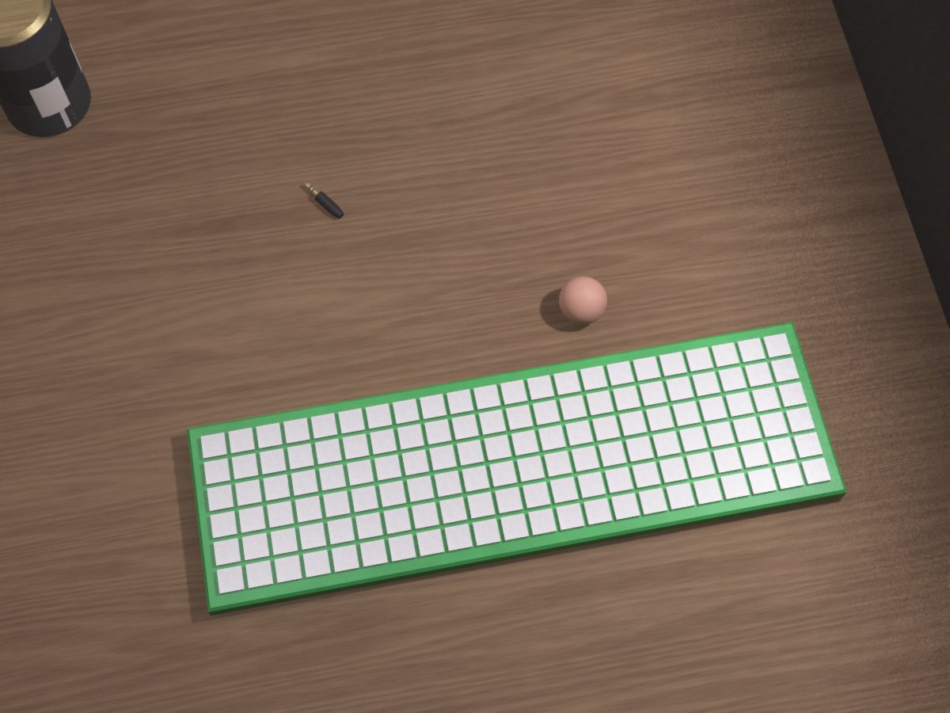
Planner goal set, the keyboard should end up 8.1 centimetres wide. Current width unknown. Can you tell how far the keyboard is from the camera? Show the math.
Physical size ≈ 13.0 cm
Opposite edges: (494, 375), (528, 555)
Size in the image = √((528 − 494)² + (555 − 375)²) = 183 px
Focal length ≈ 1380 px
Distance from the camera = focal length × physical size ÷ size in the image = 1380 × 13.0 ÷ 183 = 98.0 cm
